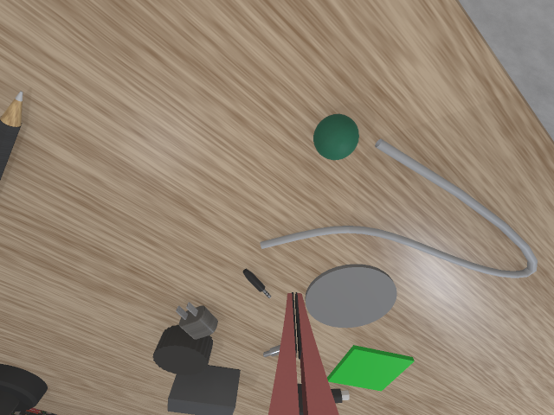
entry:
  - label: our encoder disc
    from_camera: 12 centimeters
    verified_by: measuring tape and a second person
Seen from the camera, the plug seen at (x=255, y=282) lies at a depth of 22.3 centimeters.
